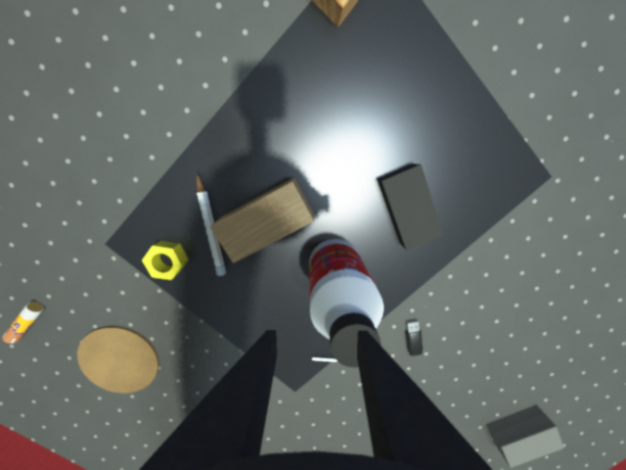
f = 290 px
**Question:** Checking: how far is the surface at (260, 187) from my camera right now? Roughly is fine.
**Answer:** 0.27 m

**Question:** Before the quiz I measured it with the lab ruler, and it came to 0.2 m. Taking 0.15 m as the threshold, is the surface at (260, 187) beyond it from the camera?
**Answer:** yes

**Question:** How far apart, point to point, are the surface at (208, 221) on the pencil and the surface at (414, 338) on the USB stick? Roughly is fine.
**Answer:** 0.18 m

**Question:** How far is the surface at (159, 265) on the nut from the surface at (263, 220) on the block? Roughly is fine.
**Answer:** 0.09 m

